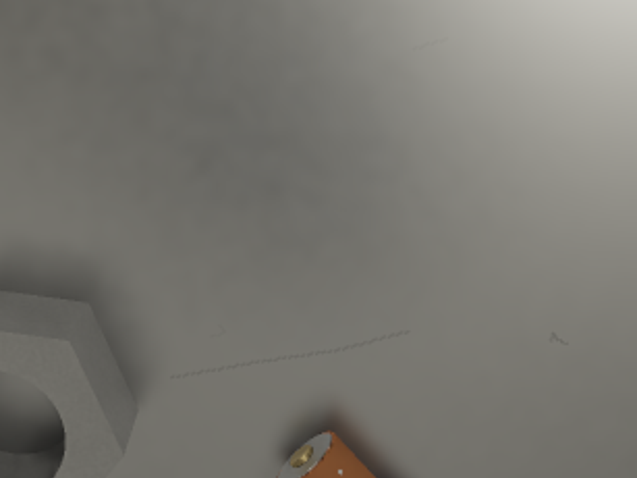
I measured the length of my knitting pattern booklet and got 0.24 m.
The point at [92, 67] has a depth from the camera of 0.23 m.
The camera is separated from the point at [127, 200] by 0.24 m.
